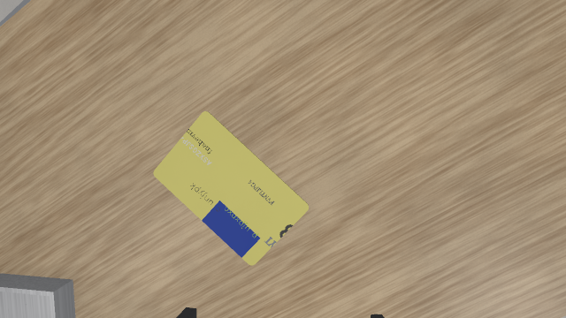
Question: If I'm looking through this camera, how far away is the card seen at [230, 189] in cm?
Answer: 20.9 centimetres

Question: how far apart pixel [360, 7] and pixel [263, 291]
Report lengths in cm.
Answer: 17.7 centimetres

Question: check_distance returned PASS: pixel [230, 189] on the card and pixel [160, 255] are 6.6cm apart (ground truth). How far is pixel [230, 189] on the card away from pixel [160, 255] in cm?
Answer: 6.6 centimetres

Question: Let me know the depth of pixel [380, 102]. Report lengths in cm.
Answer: 19.1 centimetres

